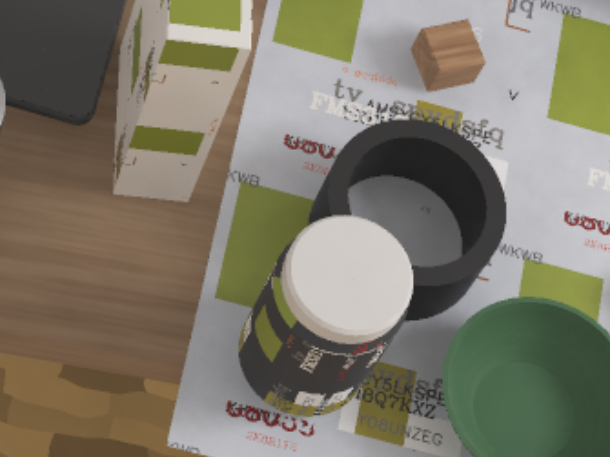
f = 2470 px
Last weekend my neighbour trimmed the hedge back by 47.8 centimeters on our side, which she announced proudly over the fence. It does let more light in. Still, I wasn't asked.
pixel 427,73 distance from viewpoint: 139 centimeters
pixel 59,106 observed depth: 133.2 centimeters
